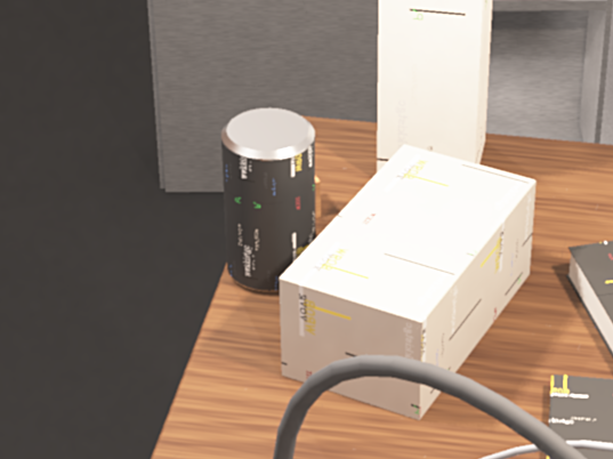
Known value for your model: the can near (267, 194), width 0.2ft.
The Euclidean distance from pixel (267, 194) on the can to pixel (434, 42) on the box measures 0.6ft.
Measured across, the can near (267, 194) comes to 0.2ft.
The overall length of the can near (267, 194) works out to 0.4ft.
